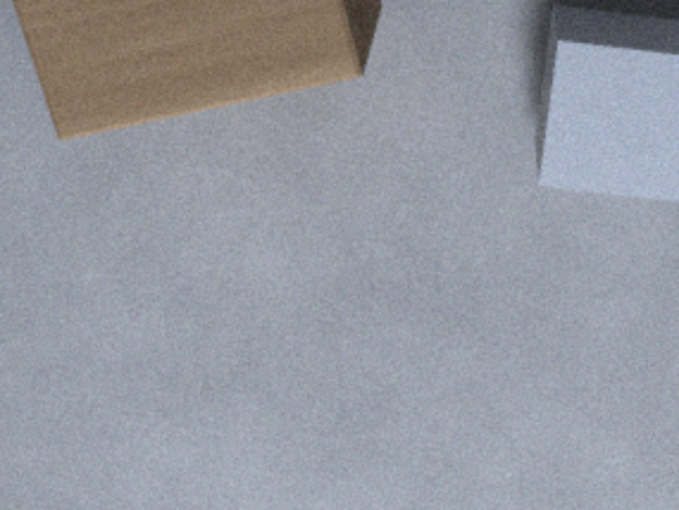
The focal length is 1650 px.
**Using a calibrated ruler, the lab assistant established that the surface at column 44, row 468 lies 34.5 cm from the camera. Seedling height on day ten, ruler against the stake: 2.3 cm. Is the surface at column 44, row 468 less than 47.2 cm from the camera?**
Yes.

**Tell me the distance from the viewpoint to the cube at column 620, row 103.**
The depth is 27.9 cm.

